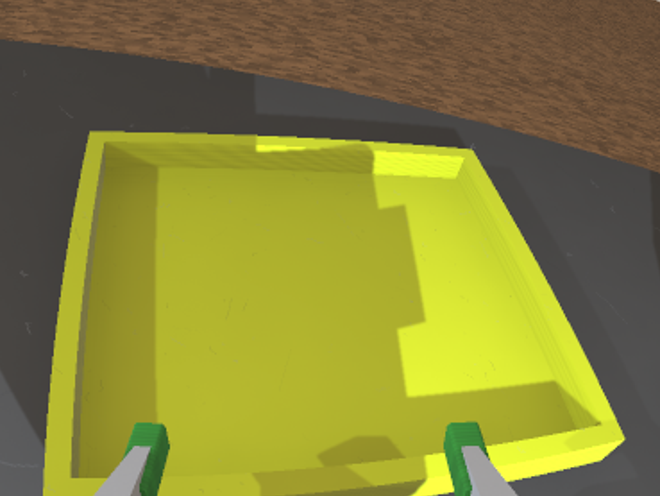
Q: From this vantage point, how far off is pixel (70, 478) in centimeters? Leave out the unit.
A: 14.1
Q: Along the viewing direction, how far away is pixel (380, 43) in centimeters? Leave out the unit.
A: 203
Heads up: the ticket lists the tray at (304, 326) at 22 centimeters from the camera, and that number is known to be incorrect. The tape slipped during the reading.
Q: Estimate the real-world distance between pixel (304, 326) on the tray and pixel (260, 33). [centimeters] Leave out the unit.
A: 186.7
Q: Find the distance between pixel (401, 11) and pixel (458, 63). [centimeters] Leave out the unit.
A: 45.1
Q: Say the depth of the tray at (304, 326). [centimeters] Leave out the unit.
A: 21.4
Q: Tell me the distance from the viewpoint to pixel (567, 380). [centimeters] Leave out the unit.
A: 21.1
